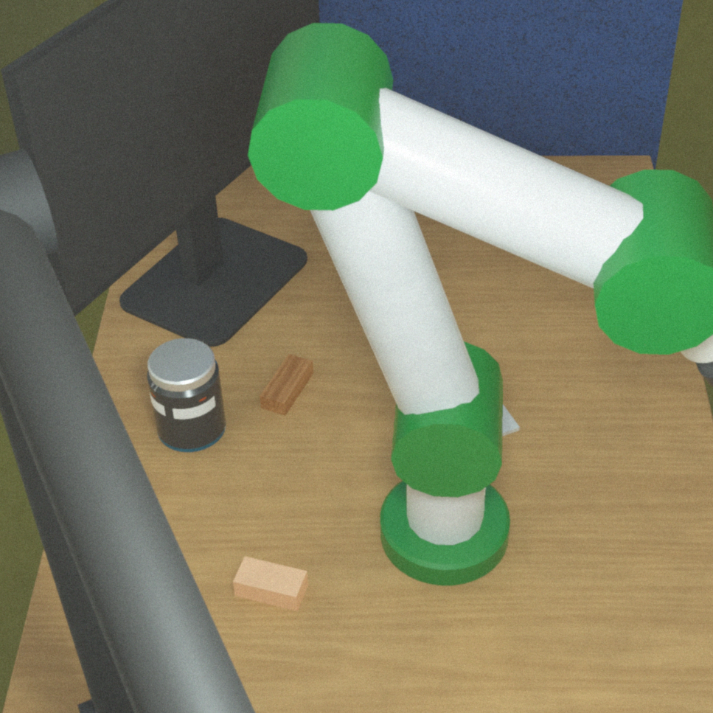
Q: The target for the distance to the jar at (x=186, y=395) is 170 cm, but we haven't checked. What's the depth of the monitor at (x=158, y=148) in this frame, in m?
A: 1.5
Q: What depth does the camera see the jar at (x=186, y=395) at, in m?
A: 1.43
